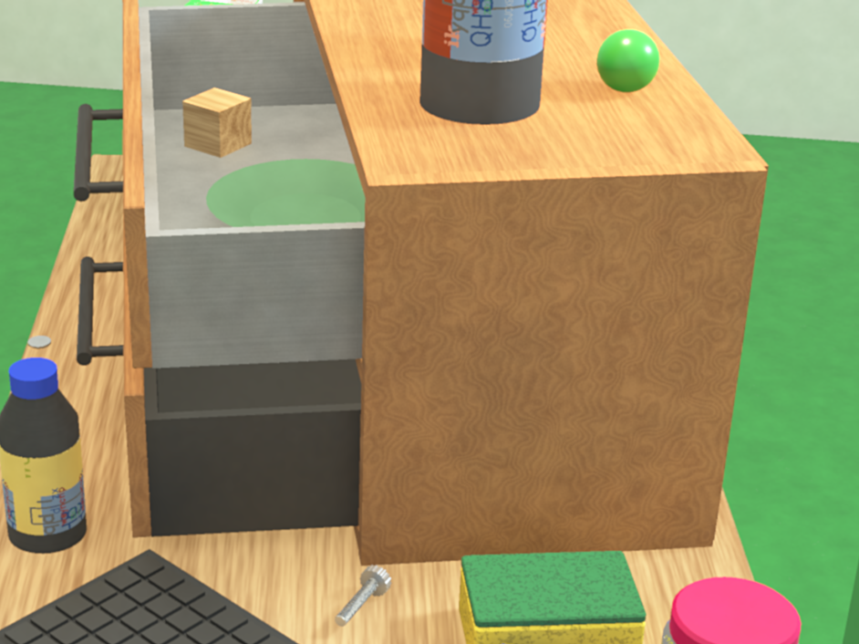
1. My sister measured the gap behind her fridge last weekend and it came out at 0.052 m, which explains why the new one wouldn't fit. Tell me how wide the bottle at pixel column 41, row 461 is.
about 0.051 m
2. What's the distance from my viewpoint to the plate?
about 1.24 m
